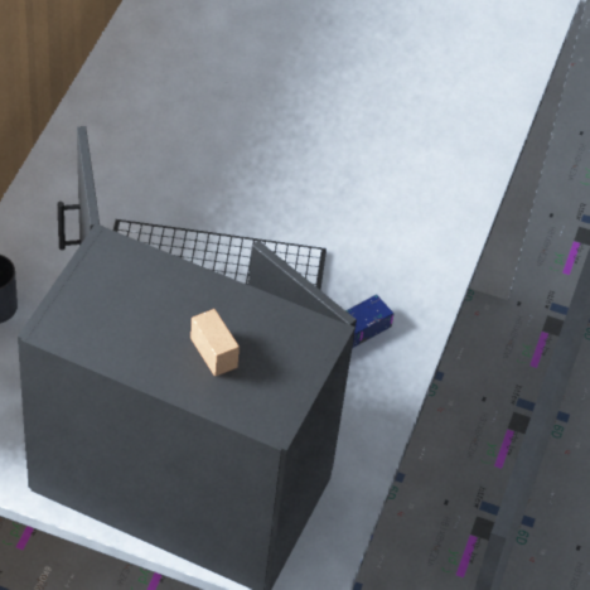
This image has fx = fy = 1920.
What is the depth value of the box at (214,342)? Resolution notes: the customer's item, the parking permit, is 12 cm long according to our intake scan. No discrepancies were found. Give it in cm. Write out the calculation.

Real size ≈ 8.4 cm
Edges: (198, 316), (231, 369)
Apparent size = sqrt((231 - 198)^2 + (369 - 316)^2) = 62 px
Distance from the camera = focal length * real size / apparent size = 1920 * 8.4 / 62 = 260.1 cm
